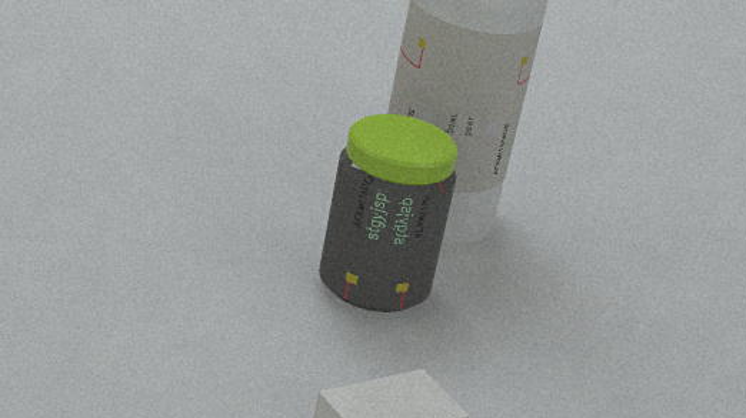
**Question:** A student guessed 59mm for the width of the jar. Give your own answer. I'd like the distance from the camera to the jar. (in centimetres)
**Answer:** 99 centimeters

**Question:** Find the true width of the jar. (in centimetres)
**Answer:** 7 centimeters

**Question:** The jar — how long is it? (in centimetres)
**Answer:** 12.2 centimeters

